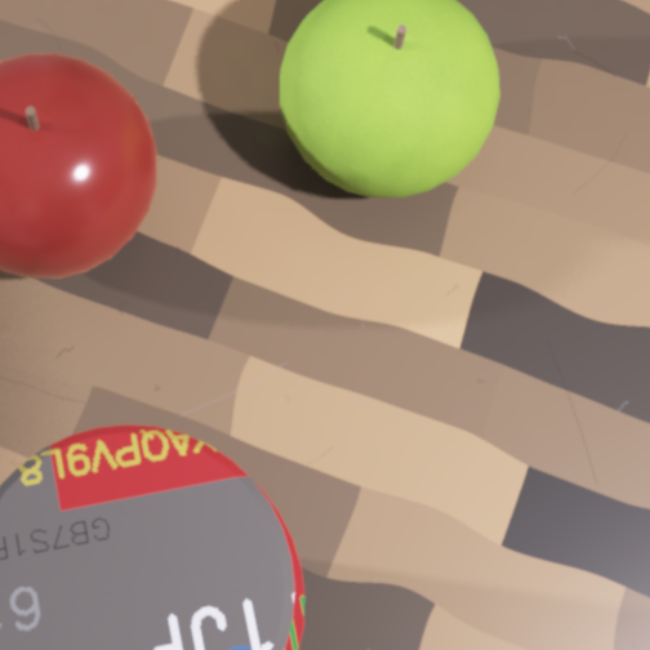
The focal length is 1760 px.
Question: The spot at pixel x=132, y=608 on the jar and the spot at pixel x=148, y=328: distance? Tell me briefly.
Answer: The distance is about 18.2 centimeters.

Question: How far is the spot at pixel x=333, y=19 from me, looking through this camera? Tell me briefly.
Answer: 47.2 centimeters or so.

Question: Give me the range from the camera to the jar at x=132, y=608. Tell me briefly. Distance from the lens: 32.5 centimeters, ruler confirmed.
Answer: It's 32.5 centimeters away.

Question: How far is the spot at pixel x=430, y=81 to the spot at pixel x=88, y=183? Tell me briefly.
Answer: It comes to 9.4 centimeters.

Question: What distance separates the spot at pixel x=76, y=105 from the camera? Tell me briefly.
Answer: It's 45.7 centimeters away.

